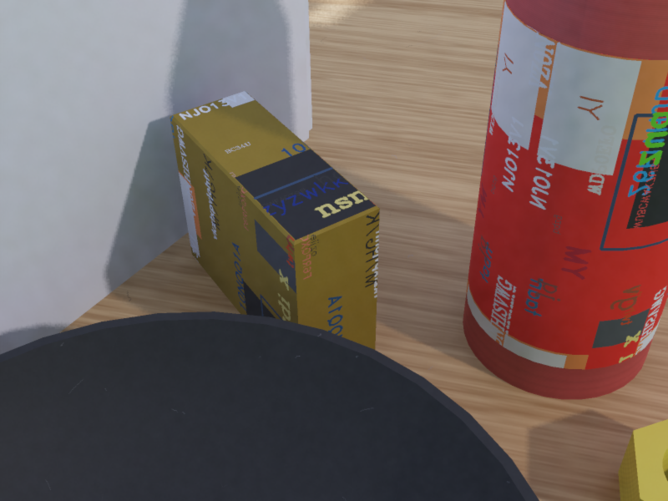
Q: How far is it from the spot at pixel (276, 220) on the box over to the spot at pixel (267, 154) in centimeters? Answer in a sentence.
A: The Euclidean distance from the spot at pixel (276, 220) on the box to the spot at pixel (267, 154) measures 3.4 cm.
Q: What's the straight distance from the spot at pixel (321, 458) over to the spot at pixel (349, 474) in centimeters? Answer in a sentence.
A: The direct distance between the spot at pixel (321, 458) and the spot at pixel (349, 474) works out to 0.9 cm.
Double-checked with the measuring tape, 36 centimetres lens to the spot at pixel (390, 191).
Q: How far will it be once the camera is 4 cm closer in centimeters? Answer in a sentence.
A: That comes to 32 cm.
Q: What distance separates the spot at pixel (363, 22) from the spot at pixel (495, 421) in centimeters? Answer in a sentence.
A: The direct distance between the spot at pixel (363, 22) and the spot at pixel (495, 421) works out to 28.3 cm.
